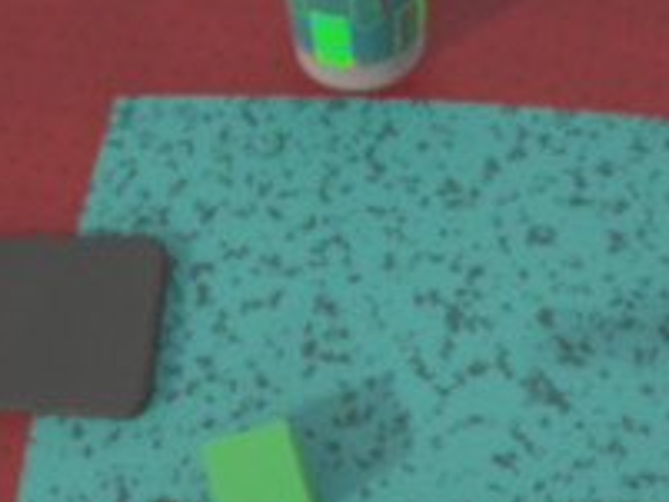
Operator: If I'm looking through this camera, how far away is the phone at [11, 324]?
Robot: 262 mm
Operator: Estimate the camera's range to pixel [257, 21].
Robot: 328 mm
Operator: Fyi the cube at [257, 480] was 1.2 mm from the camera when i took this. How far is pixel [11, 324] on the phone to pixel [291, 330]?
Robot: 104 mm
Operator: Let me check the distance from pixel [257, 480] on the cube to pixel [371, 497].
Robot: 41 mm
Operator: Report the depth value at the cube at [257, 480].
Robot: It looks closer to 211 mm, so I'd double-check that 1.2 mm.
